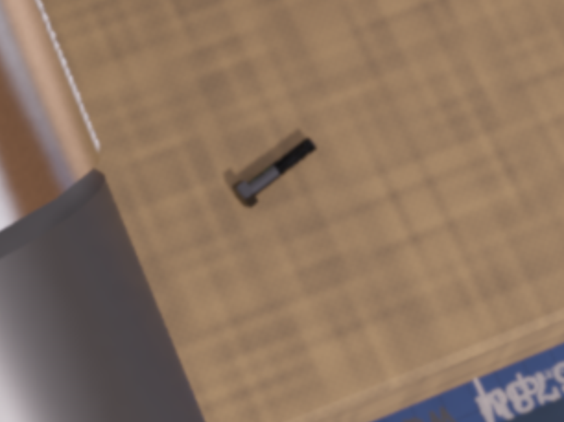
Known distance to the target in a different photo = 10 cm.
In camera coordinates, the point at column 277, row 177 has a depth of 49.6 cm.
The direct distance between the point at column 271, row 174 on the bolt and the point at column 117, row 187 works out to 3.7 cm.
